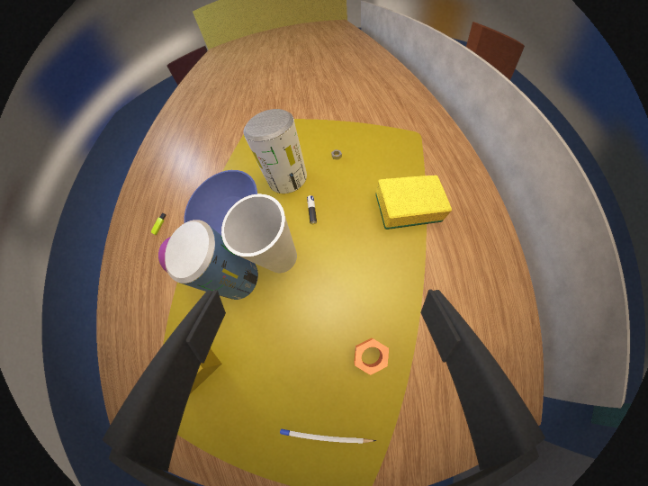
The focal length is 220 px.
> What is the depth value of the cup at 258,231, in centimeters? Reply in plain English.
The distance between the lens and the cup at 258,231 is 26.2 cm.
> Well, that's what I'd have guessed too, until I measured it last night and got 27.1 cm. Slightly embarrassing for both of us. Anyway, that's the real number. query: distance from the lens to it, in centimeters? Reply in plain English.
The depth of the cup at 258,231 is 27.1 cm.
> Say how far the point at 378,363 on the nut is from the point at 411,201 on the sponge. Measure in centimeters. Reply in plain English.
A string stretched from the point at 378,363 on the nut to the point at 411,201 on the sponge would measure 21.8 cm.
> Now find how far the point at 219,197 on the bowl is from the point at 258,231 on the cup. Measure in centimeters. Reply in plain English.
Straight-line distance, the point at 258,231 on the cup to the point at 219,197 on the bowl: 14.5 cm.
